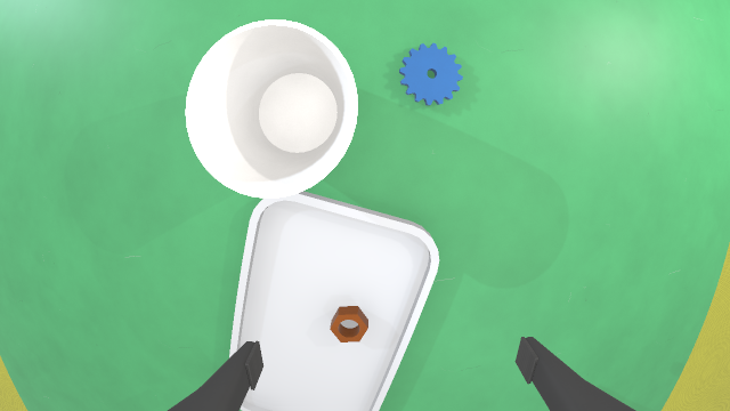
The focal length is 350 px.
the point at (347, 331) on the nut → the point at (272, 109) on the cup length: 17.9 cm
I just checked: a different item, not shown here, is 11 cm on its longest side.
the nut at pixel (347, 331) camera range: 27 cm
